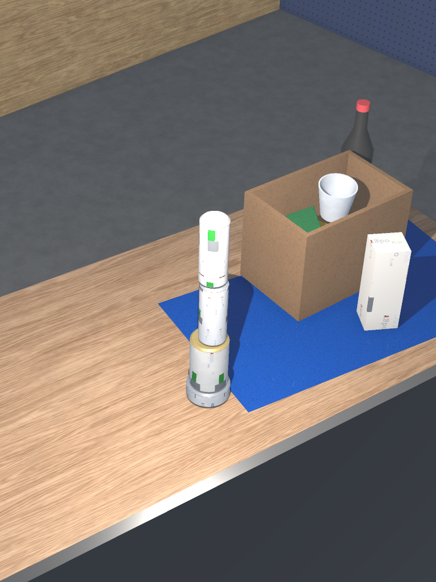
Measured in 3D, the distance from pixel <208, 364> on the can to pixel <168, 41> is 347 centimeters.
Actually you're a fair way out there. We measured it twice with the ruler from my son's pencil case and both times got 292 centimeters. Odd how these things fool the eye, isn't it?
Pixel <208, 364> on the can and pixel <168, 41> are 292 centimeters apart.
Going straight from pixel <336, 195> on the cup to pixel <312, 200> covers 6 centimeters.
